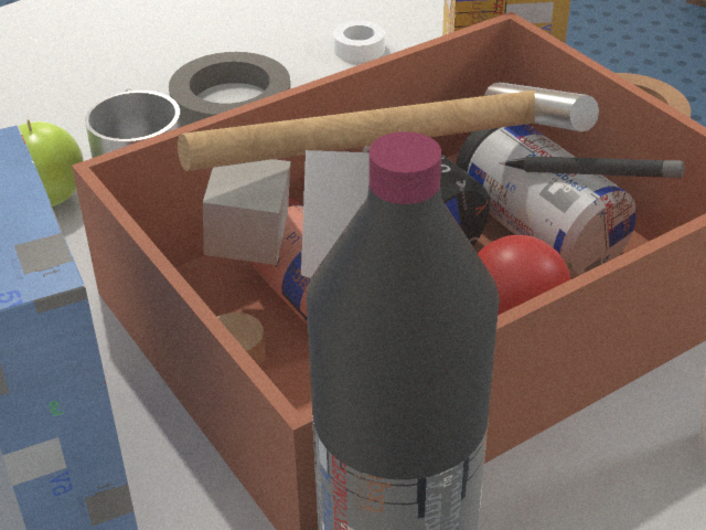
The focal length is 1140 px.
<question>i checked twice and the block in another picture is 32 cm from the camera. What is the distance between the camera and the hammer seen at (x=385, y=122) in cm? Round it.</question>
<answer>81 cm.</answer>
